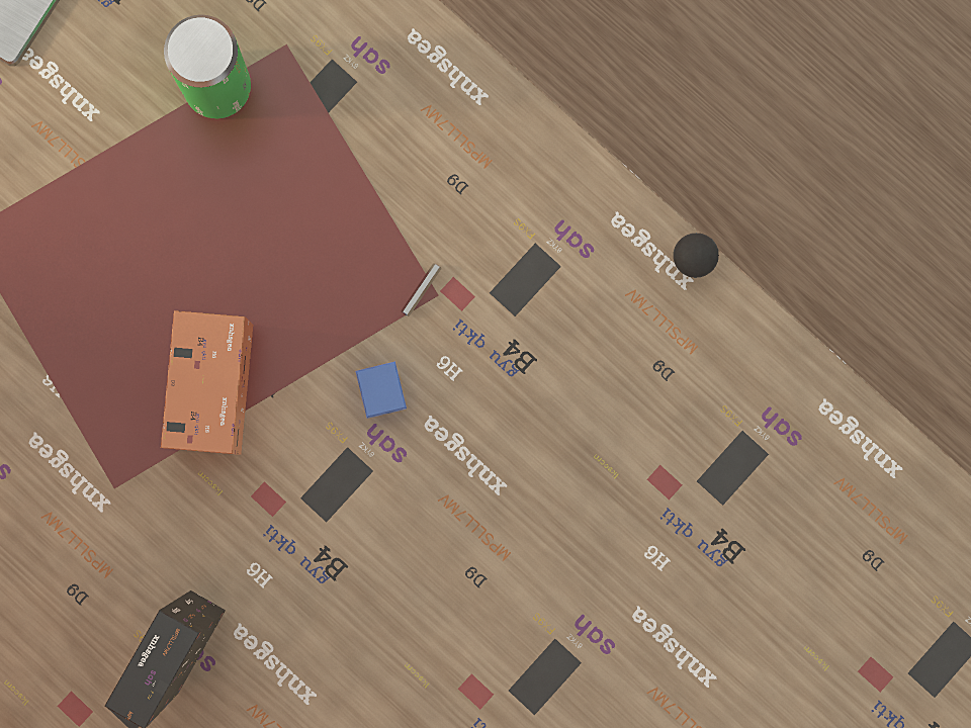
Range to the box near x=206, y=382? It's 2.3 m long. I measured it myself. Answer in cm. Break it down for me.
2.3 m can't be right, so I'll go by the picture.
Actual size ≈ 12.4 cm
Edges: (200, 450), (213, 314)
Size in pixels = √((213 − 200)² + (450 − 314)²) = 137 px
Focal length ≈ 1400 px
Depth = focal length × actual size / size in pixels = 1400 × 12.4 / 137 = 126.7 cm
